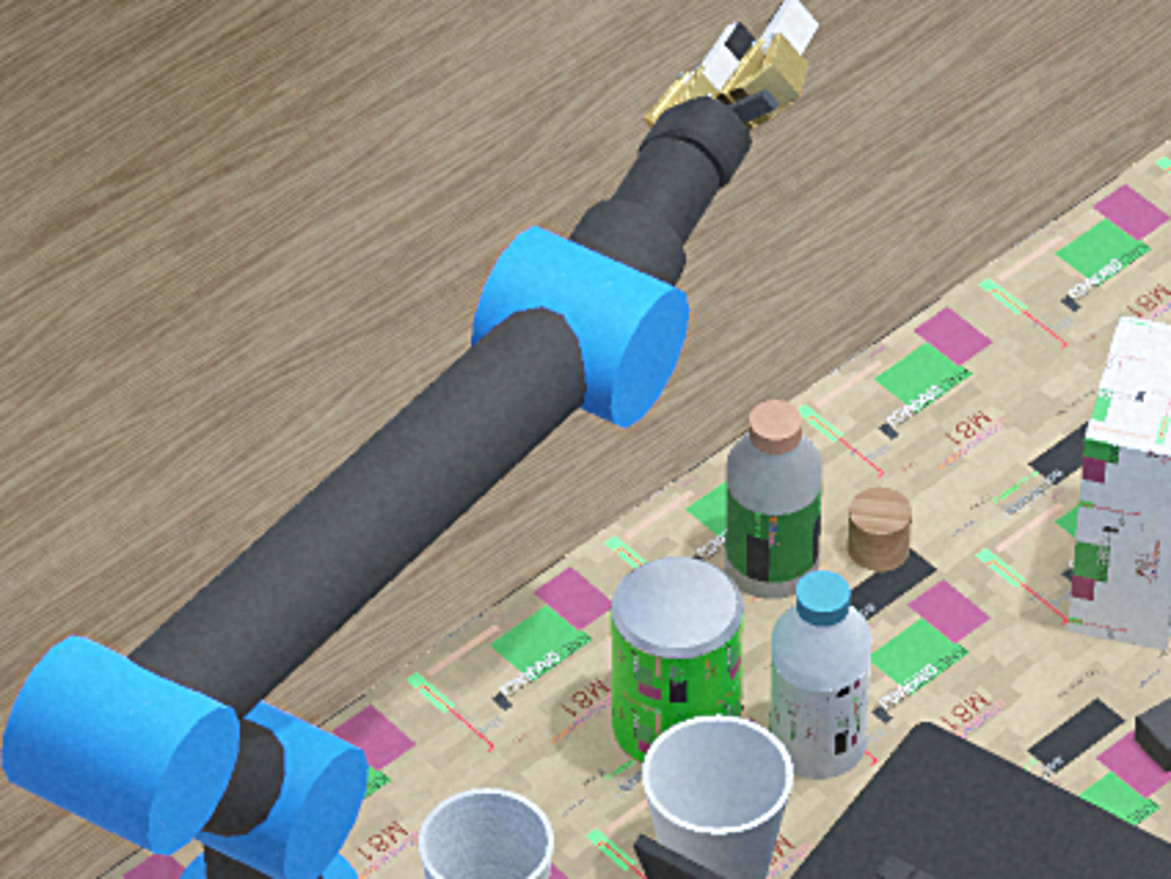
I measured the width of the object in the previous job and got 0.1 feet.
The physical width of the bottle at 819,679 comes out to 0.2 feet.
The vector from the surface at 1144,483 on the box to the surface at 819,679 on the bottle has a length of 0.7 feet.
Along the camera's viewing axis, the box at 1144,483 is 10.5 feet out.
